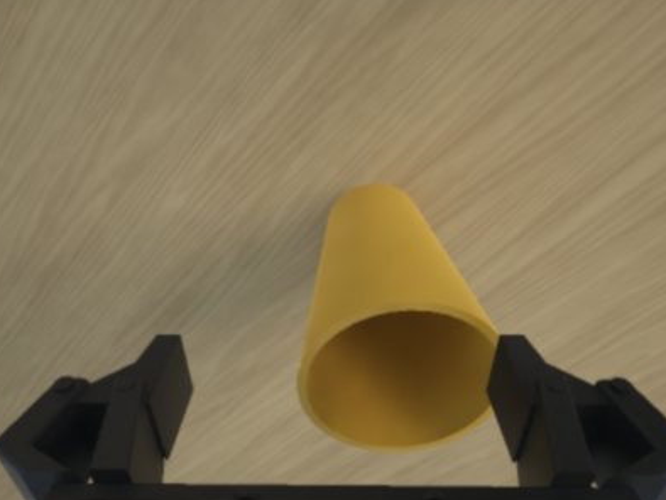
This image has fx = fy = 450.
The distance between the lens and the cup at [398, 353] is 199 mm.
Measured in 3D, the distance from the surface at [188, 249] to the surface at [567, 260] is 212 mm.
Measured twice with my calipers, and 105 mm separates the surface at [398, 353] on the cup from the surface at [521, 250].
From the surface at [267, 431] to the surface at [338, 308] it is 232 mm.
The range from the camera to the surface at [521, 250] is 257 mm.
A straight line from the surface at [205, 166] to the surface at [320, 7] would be 89 mm long.
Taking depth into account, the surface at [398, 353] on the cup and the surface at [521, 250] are 105 mm apart.
